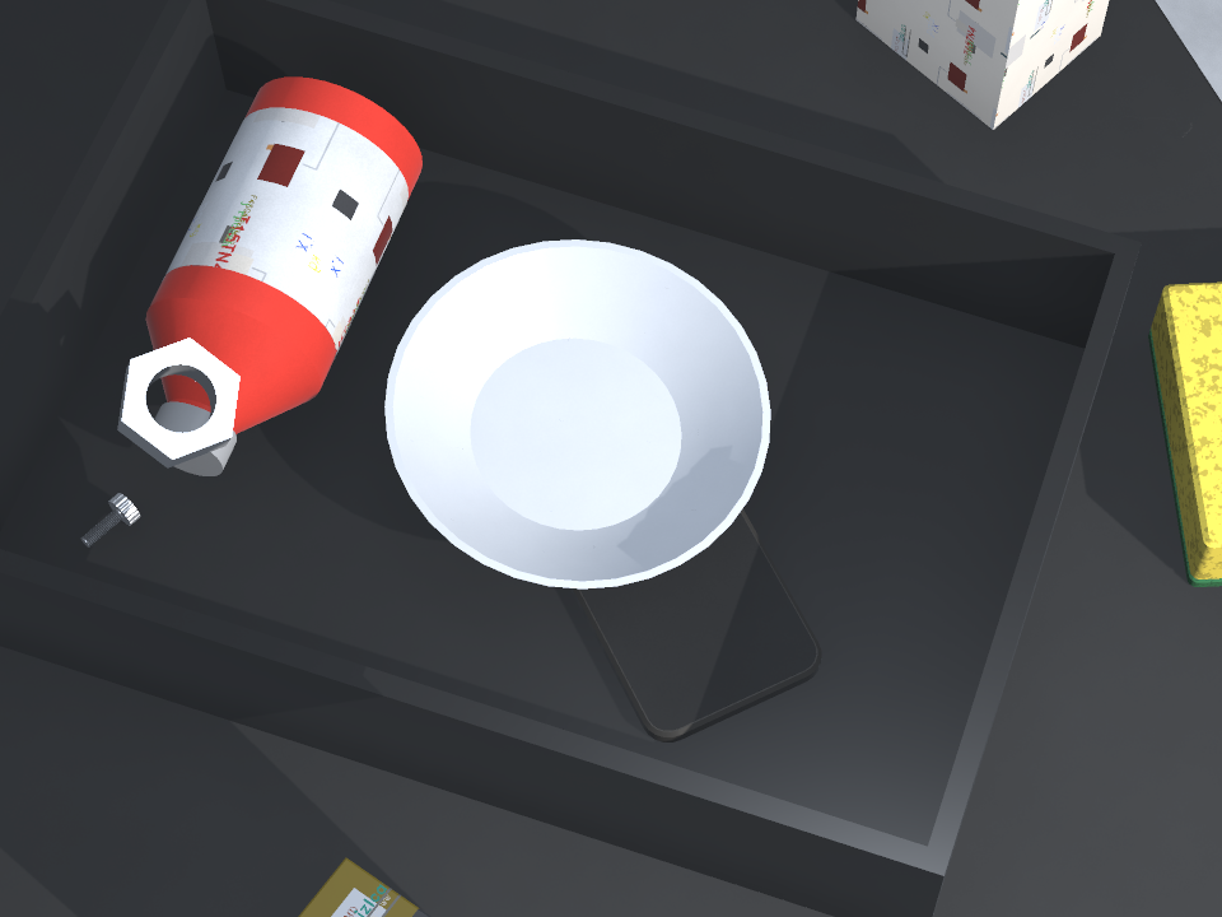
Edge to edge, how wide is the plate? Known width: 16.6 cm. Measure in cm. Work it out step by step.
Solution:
True size = 16.6 cm (from the question)
There's nothing to calculate: the width is 16.6 cm.
